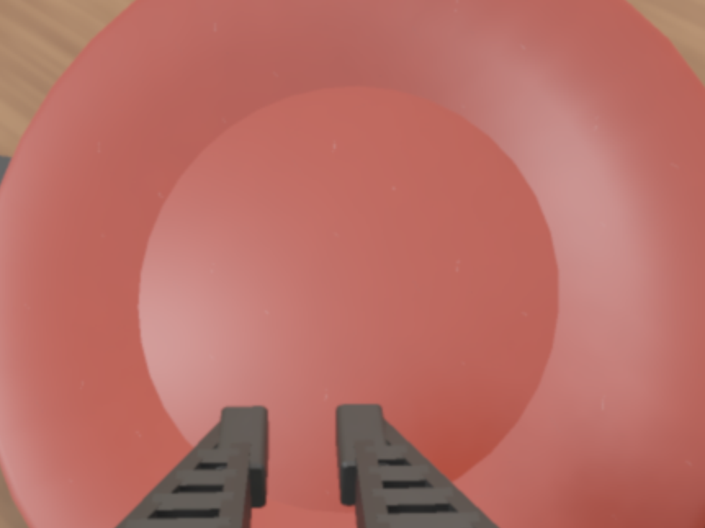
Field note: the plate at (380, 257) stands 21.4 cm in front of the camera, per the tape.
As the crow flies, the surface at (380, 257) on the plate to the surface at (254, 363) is 4.7 cm.
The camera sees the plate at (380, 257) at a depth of 21.4 cm.
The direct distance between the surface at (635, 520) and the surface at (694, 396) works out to 3.2 cm.
